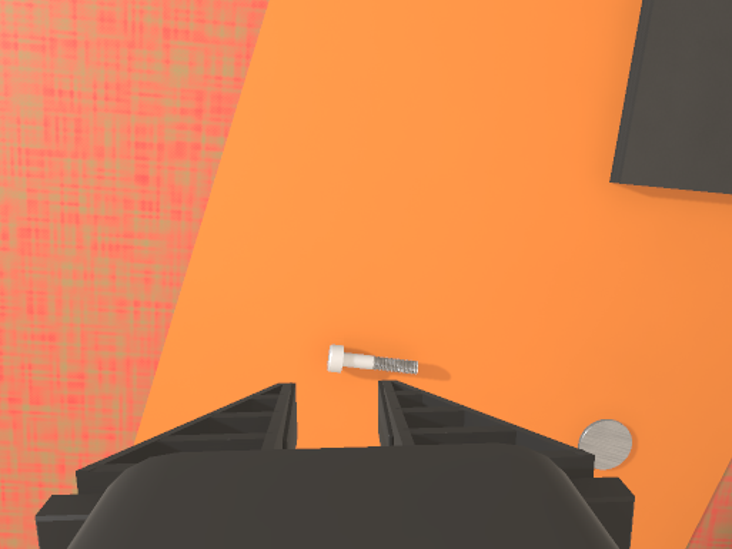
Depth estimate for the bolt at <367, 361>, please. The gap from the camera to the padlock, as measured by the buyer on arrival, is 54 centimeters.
23.1 centimeters.
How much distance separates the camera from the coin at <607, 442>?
25.6 centimeters.
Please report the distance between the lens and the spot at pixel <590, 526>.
6.3 centimeters.
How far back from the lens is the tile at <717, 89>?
21.7 centimeters.
